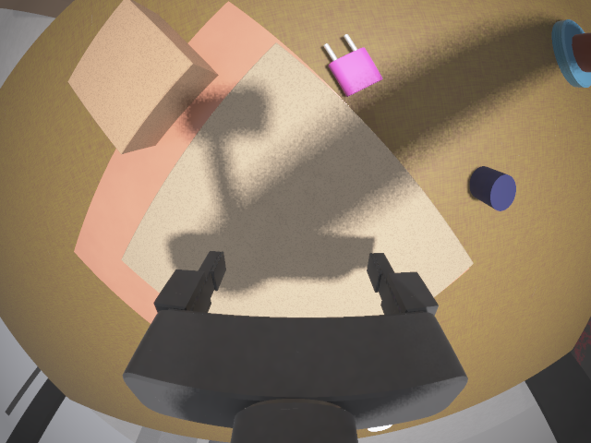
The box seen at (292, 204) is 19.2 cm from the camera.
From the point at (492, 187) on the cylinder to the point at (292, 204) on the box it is 17.8 cm.
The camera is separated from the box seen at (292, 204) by 19.2 cm.
